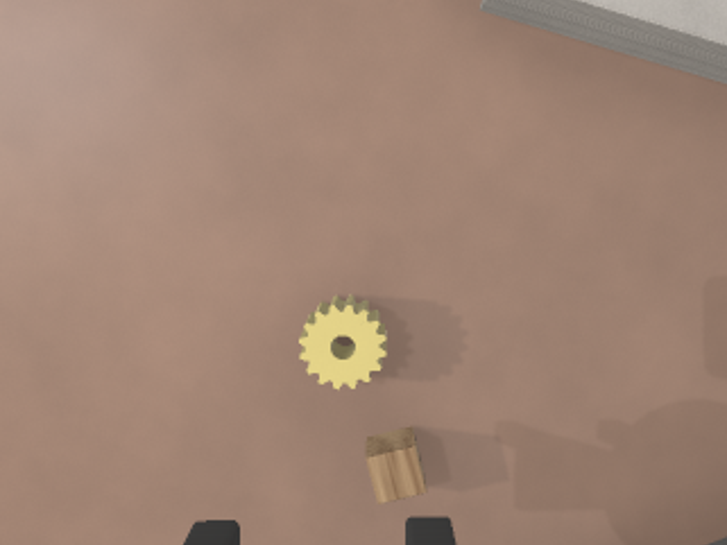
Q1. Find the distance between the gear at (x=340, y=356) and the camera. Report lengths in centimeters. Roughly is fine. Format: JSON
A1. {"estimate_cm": 22}

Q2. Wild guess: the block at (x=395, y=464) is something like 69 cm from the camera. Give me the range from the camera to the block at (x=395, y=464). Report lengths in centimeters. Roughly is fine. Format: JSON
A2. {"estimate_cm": 22}

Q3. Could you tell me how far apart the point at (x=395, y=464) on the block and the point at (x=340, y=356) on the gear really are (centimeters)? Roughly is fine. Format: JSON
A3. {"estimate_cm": 5}

